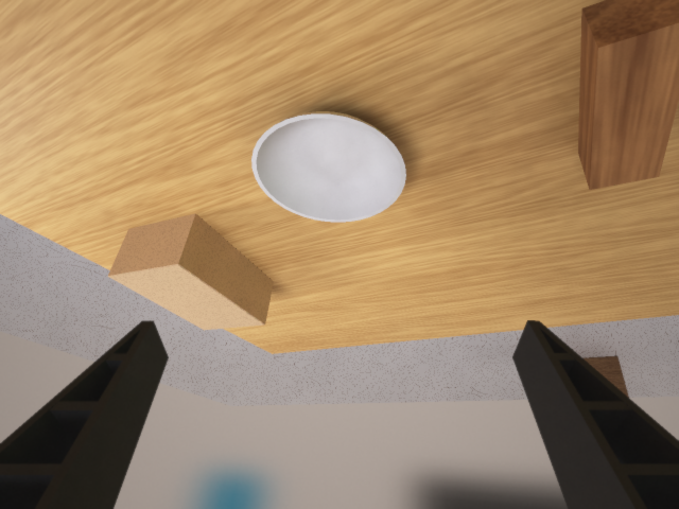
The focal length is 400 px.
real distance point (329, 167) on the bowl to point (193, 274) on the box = 15.2 cm
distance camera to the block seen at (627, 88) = 18.6 cm
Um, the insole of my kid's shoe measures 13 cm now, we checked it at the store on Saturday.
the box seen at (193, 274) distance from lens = 34.3 cm
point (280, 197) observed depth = 29.3 cm
